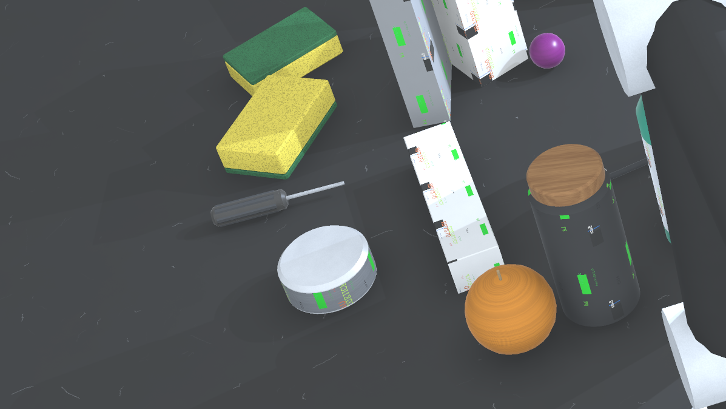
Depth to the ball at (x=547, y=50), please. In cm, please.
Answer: 183.2 cm
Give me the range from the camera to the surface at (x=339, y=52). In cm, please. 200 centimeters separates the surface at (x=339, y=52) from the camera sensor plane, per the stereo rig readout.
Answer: 200 cm
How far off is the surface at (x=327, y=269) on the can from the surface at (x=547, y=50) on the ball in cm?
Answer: 33.8 cm
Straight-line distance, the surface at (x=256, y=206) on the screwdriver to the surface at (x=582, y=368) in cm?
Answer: 40.4 cm
